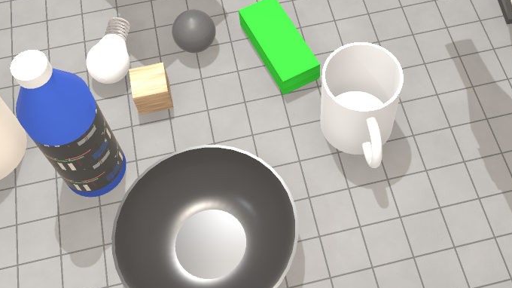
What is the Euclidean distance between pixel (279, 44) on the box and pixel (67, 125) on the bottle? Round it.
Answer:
0.27 m
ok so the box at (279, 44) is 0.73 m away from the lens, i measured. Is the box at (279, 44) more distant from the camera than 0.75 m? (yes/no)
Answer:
No
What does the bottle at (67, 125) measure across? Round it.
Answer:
0.06 m
